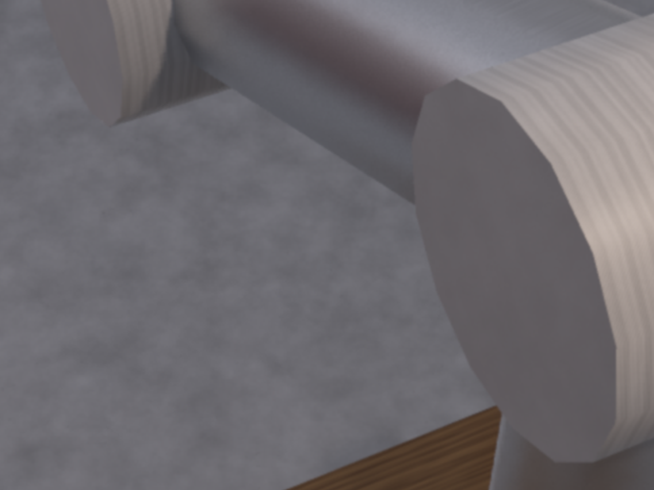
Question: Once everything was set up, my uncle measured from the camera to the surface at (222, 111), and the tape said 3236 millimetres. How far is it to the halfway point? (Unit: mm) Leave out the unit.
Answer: 1618

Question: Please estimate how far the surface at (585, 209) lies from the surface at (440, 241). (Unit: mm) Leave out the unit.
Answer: 121

